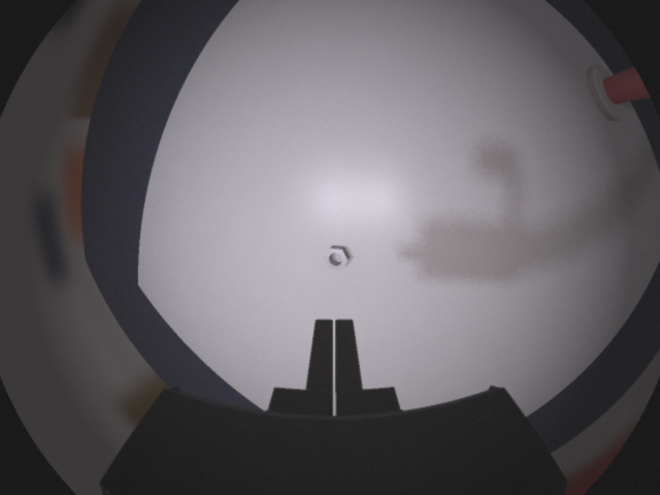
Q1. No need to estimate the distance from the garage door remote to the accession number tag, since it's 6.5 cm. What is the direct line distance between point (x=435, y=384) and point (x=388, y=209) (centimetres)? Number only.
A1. 29

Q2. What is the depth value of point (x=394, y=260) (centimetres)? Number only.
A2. 25

